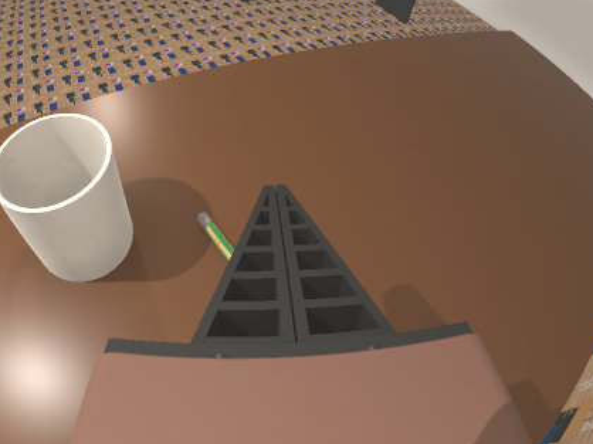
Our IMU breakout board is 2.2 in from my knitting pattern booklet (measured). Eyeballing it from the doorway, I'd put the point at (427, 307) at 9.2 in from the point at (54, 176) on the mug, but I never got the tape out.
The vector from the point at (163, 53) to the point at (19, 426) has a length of 86.3 in.
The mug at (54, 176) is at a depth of 9.1 in.
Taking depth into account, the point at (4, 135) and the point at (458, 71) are 25.6 in apart.
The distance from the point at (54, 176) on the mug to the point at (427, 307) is 12.3 in.
